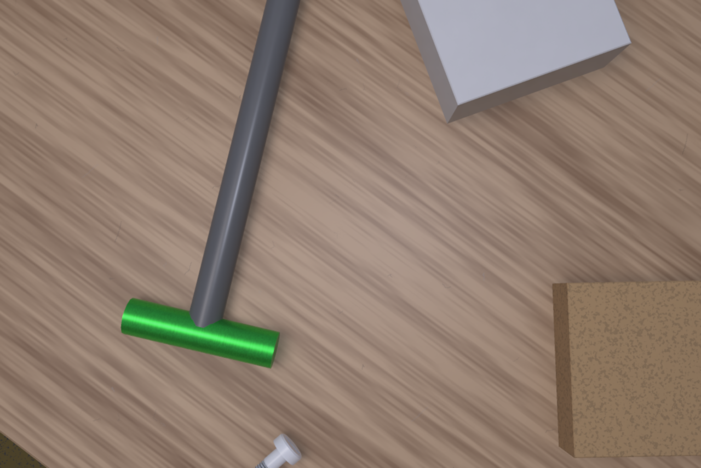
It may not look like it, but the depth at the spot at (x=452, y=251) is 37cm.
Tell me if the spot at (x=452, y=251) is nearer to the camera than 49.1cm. yes
